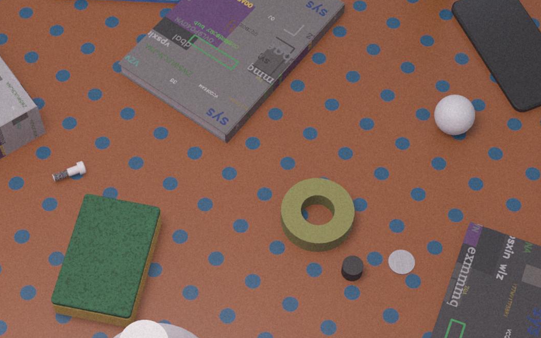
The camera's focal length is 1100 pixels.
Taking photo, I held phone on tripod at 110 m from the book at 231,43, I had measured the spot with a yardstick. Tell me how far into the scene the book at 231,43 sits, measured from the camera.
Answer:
I think there's been a mix-up: it looks like 113.2 cm, not 110 m.
